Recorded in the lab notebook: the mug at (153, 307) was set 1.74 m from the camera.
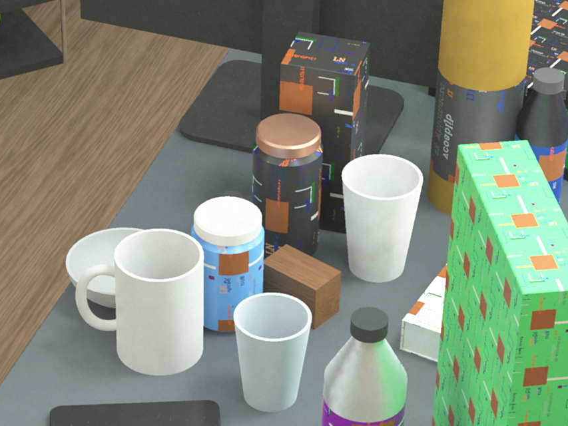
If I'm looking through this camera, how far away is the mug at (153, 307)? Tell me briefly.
The depth is 1.74 m.
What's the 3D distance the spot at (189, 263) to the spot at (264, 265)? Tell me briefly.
Straight line: 0.09 m.
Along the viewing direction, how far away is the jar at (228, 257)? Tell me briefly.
1.78 m from the camera.
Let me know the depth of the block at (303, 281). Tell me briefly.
1.83 m.
